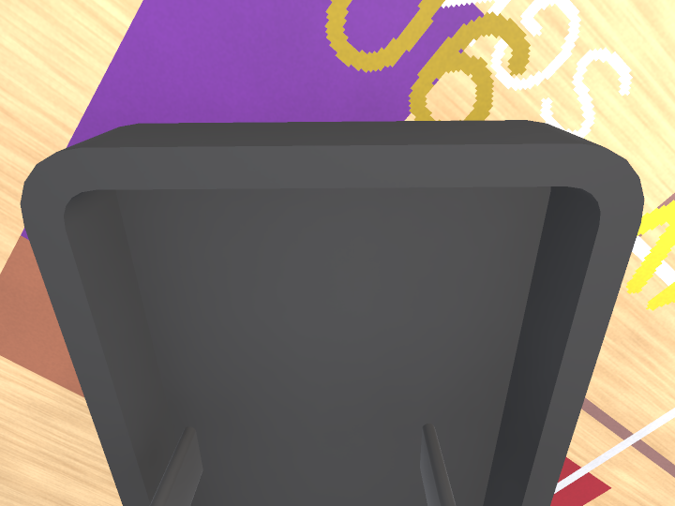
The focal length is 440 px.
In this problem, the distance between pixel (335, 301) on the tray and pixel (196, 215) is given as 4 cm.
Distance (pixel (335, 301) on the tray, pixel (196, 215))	4 cm
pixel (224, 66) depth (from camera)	9.1 cm
